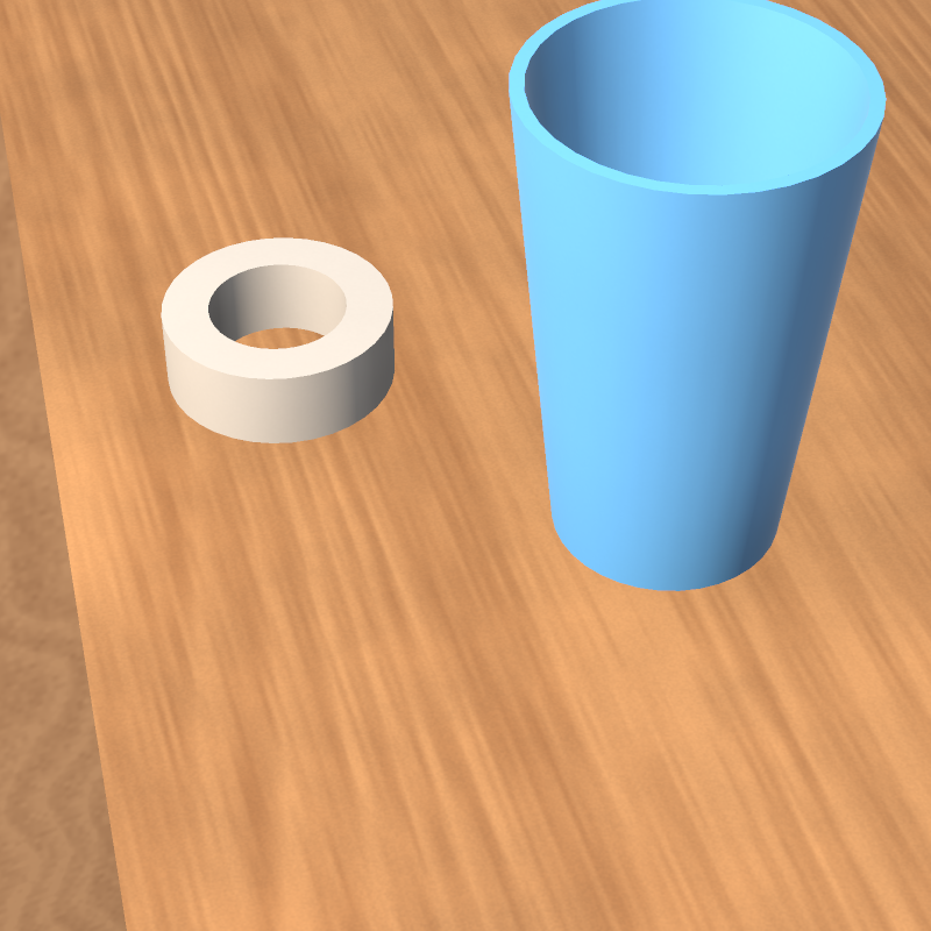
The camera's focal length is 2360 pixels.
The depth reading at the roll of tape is 20.8 inches.
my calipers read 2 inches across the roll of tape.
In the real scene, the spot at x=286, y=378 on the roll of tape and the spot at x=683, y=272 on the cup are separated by 4.7 inches, point to point.
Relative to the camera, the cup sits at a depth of 16.9 inches.
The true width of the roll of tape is 2 inches.
